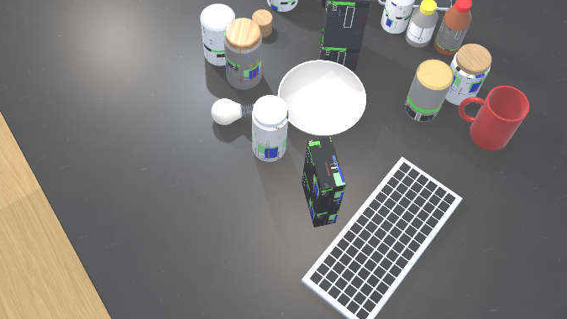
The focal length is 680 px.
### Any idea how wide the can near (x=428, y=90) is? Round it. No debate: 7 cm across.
7 cm.

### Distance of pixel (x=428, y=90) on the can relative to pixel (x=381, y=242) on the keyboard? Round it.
32 cm.

